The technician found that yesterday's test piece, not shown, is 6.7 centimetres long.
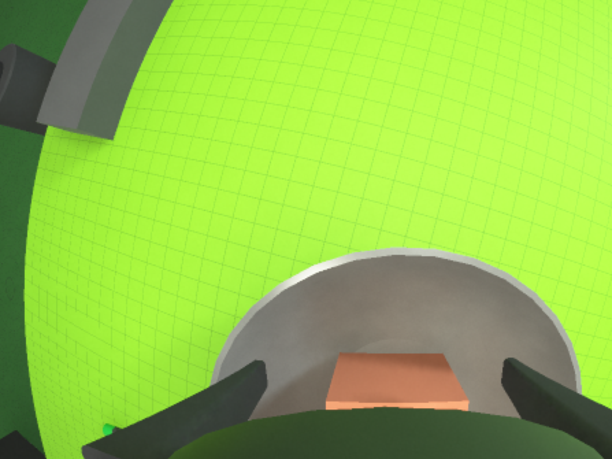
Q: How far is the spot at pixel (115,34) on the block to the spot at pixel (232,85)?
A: about 9.8 centimetres
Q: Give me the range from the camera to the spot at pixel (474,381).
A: about 17 centimetres
